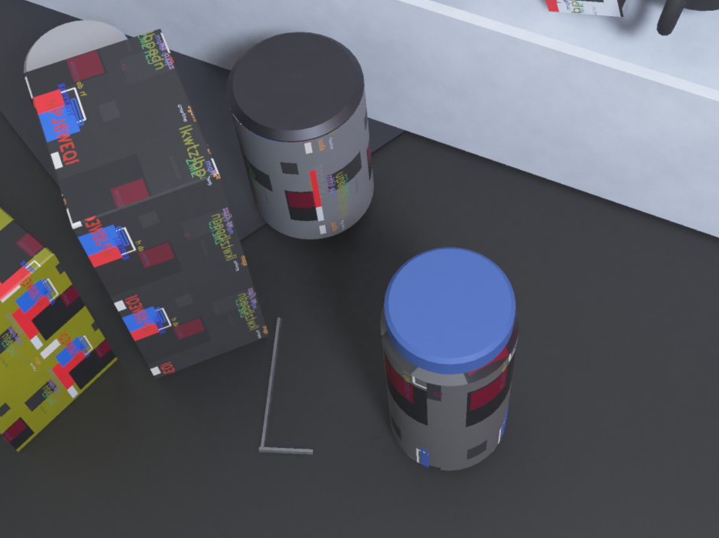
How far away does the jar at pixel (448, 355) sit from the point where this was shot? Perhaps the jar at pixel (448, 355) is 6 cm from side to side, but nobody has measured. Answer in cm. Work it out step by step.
Real size ≈ 6.0 cm
Edge pixels: (385, 365), (515, 352)
Apparent size = sqrt((515 - 385)^2 + (365 - 352)^2) = 131 px
Focal length ≈ 1130 px
Depth = focal length * real size / apparent size = 1130 * 6.0 / 131 = 51.8 cm
